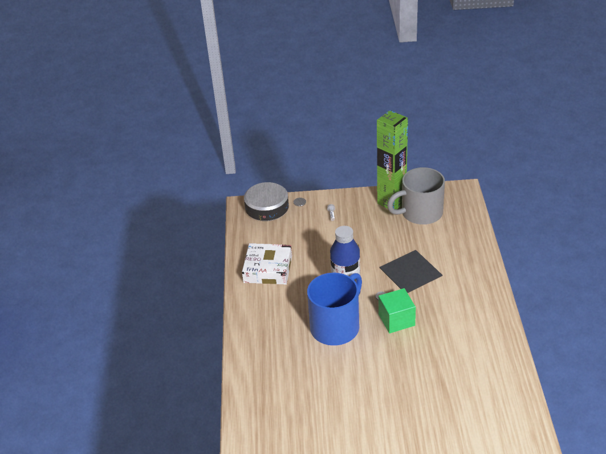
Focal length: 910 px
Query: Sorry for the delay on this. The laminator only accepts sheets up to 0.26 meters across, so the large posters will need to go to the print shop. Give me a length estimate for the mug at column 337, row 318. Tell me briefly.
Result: Along its longest axis, the mug at column 337, row 318 measures 0.12 meters.
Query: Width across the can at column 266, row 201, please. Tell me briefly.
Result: The width of the can at column 266, row 201 is 0.08 meters.
